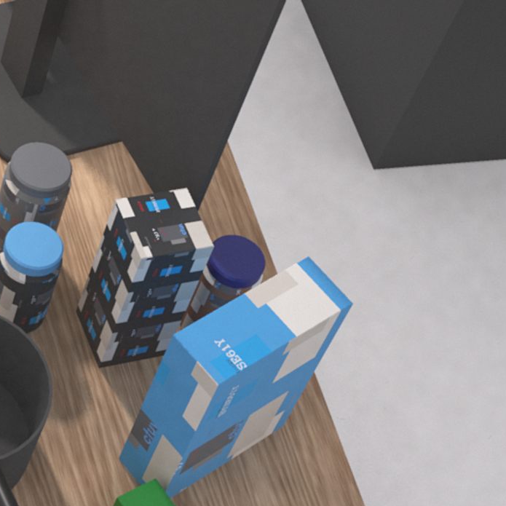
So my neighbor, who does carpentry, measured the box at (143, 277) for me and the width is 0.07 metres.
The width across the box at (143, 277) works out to 0.07 metres.
